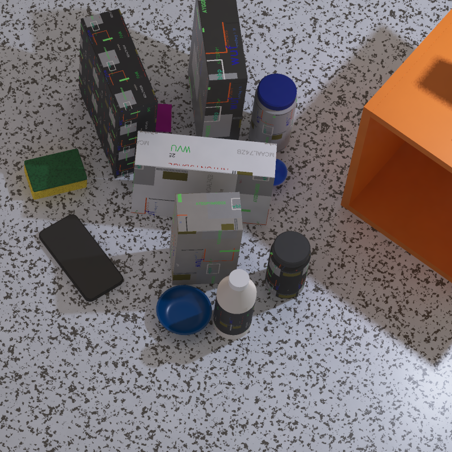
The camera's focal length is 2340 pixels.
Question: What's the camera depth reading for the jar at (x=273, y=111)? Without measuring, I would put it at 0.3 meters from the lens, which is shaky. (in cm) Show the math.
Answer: Real span ≈ 6.4 cm
Edges: (252, 108), (293, 116)
Span in pixels = sqrt((293 - 252)^2 + (116 - 108)^2) = 42 px
Distance from the camera = focal length * real span / span in pixels = 2340 * 6.4 / 42 = 356.6 cm
